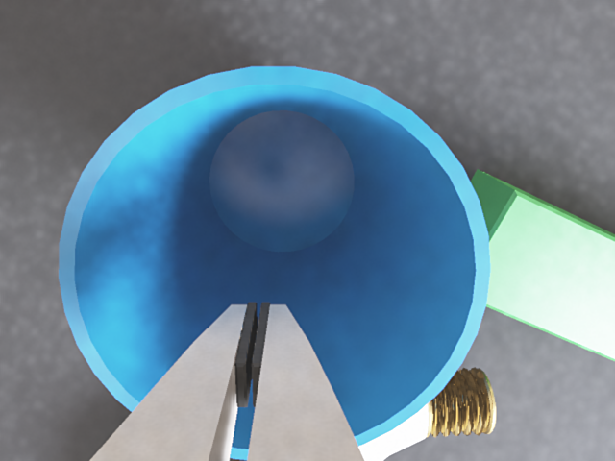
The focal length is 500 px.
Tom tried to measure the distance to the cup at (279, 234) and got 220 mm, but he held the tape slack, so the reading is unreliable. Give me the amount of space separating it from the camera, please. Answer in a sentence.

That's 196 mm.

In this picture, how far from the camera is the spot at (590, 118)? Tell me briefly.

About 190 mm from the camera.

